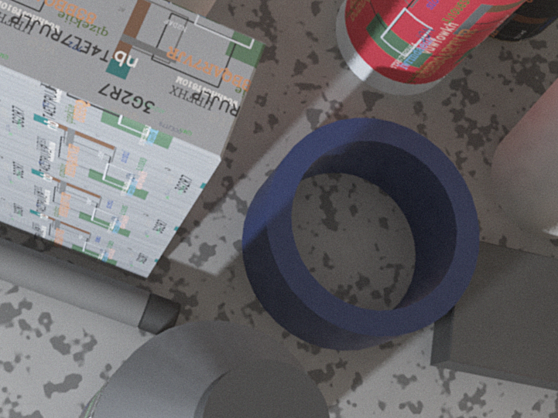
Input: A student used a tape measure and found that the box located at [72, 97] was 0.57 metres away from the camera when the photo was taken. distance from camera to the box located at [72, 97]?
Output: 0.57 metres
